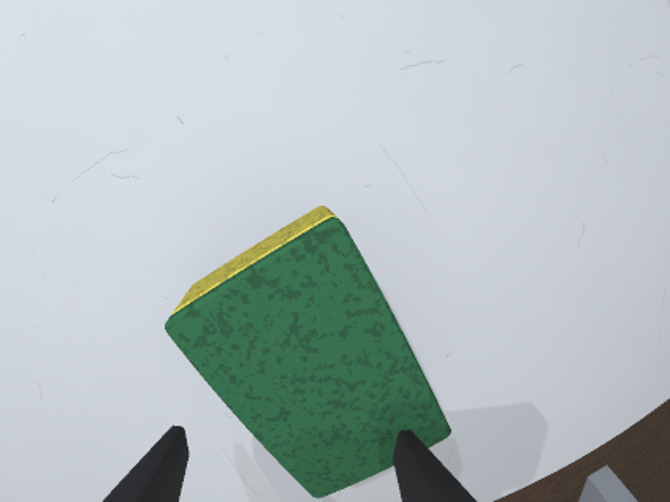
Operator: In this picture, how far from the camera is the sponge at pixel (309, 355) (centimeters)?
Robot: About 10.1 centimeters.
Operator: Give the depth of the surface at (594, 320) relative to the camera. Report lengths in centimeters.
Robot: About 15.8 centimeters.
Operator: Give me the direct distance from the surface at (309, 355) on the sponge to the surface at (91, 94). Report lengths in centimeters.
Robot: About 12 centimeters.
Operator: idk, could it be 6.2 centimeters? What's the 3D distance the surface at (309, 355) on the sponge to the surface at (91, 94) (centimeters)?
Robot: About 12 centimeters.
